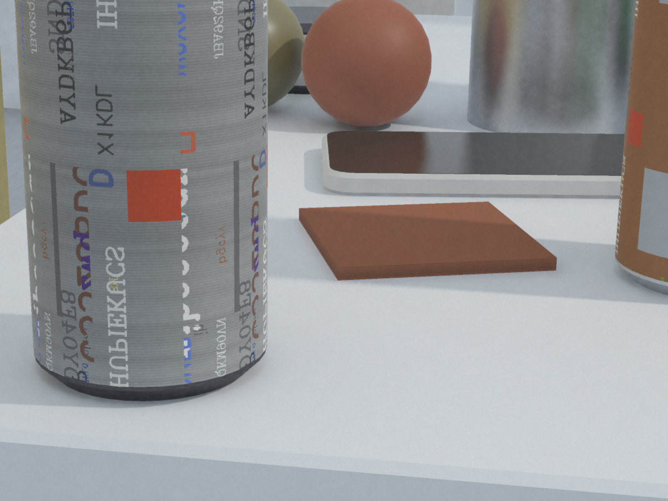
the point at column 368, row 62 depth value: 54 centimetres
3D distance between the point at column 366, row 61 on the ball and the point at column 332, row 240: 17 centimetres
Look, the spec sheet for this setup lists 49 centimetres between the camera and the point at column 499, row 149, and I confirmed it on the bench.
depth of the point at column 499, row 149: 49 centimetres
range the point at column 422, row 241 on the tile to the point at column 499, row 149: 12 centimetres
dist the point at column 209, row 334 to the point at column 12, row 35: 401 centimetres
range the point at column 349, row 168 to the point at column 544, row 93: 13 centimetres
